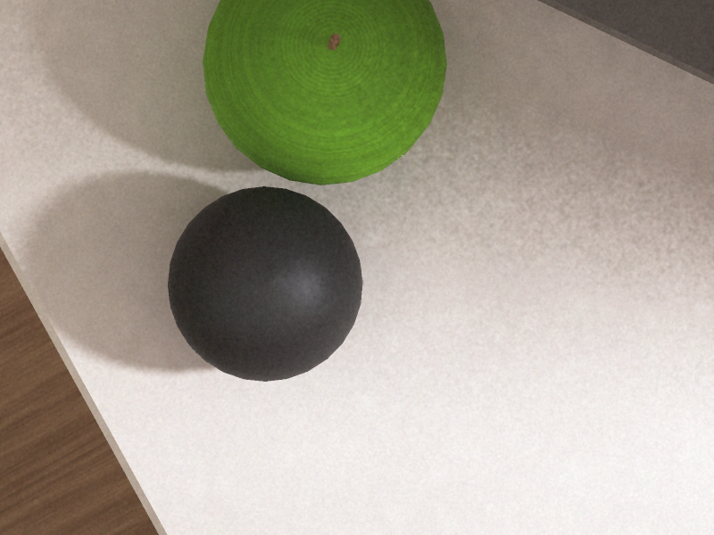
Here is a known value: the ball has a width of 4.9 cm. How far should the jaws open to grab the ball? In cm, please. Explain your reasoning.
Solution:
Real size = 4.9 cm (as stated)
There's nothing to calculate: the width is 4.9 cm.
